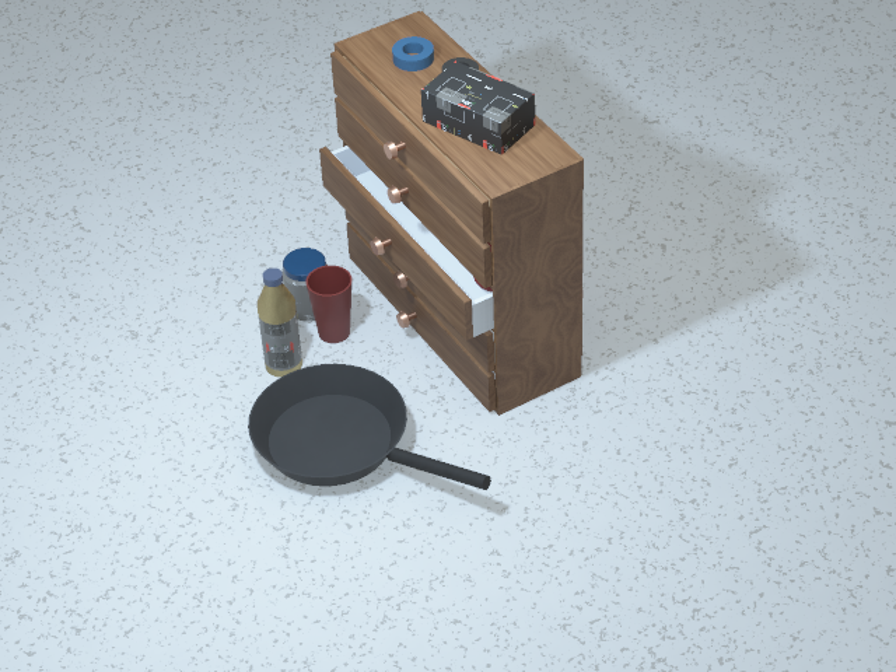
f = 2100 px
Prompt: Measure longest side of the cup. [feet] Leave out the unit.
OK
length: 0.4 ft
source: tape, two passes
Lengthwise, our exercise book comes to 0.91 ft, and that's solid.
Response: 0.4

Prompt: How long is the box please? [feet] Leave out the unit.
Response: 0.5

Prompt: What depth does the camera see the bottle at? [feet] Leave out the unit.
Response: 10.7

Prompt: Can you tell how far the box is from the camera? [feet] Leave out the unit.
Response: 9.9

